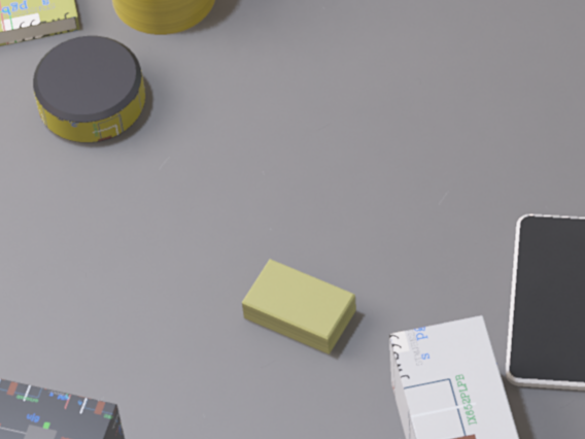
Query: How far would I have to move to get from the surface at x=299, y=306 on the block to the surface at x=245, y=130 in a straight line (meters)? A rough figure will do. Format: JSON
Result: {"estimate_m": 0.2}
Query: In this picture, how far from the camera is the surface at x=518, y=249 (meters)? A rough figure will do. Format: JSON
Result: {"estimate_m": 1.9}
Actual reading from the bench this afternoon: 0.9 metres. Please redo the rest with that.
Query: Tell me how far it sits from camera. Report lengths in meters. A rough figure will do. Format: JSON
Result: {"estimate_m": 0.9}
